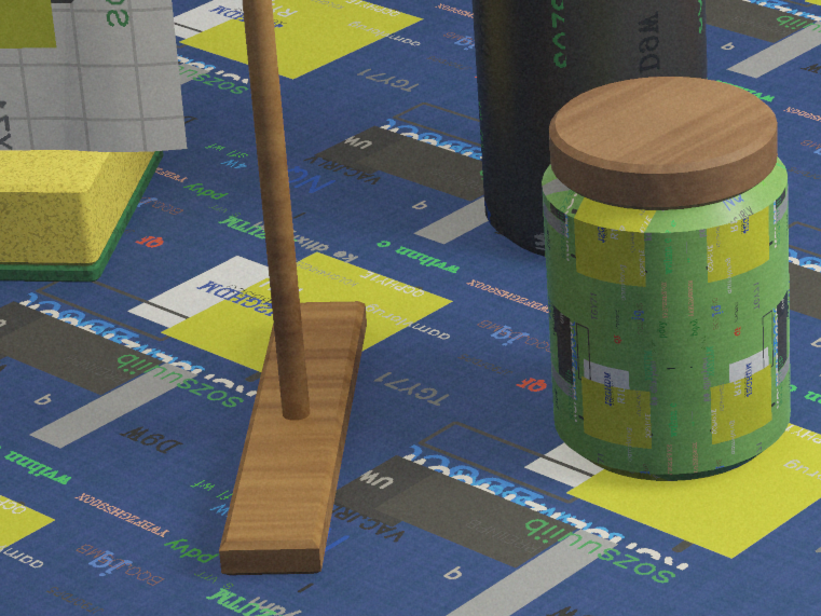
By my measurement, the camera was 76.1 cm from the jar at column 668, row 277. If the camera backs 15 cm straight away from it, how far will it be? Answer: 91.1 cm
